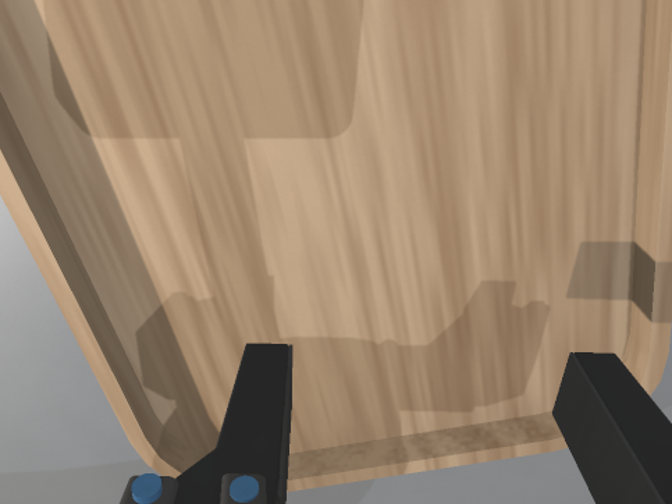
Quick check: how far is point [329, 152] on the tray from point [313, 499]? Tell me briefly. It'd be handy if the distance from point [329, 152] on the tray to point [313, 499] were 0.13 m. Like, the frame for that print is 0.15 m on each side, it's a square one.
It comes to 0.145 m.
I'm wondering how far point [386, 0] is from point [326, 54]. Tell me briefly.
Approximately 0.019 m.
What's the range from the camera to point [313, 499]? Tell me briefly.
0.229 m.
